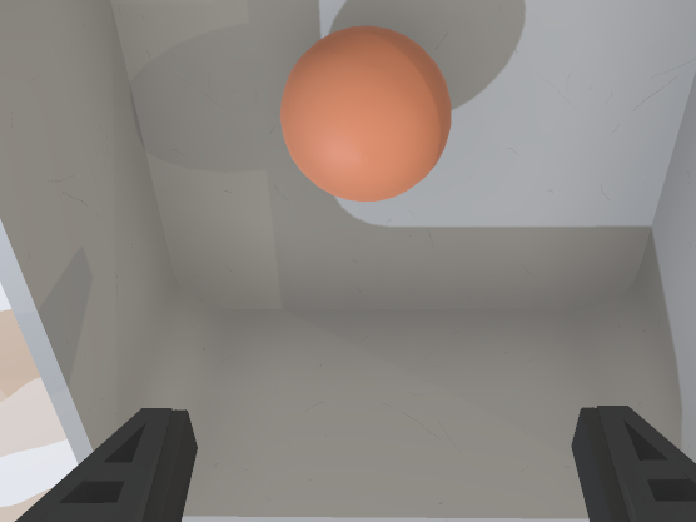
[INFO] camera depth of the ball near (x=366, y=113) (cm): 16.9
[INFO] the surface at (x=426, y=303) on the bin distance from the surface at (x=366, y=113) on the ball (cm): 10.2
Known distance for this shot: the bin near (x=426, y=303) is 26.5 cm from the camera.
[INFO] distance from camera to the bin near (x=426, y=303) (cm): 26.5
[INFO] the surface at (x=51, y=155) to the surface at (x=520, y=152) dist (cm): 13.2
